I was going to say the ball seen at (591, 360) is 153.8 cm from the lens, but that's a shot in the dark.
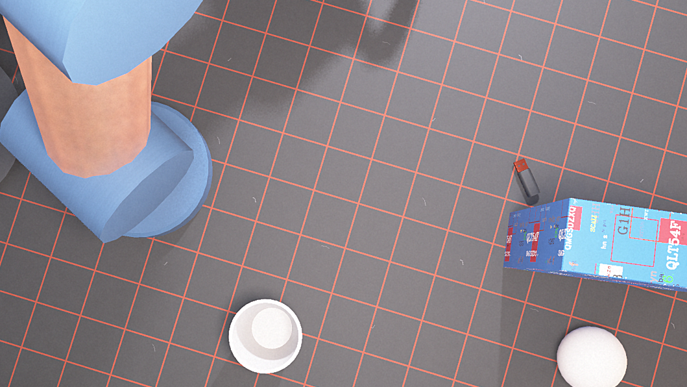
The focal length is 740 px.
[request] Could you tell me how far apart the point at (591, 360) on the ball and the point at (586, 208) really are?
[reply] 20 cm.
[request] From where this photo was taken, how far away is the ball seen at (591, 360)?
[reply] 72.2 cm.
